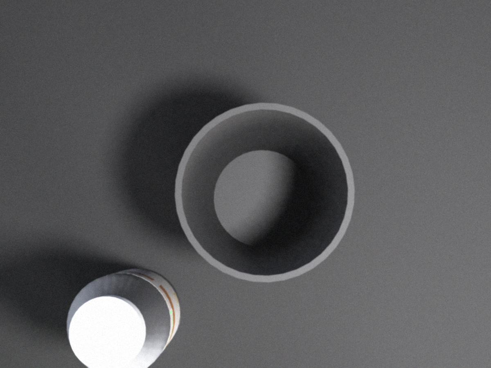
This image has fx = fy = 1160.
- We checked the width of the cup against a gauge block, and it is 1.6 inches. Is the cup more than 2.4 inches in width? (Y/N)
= N
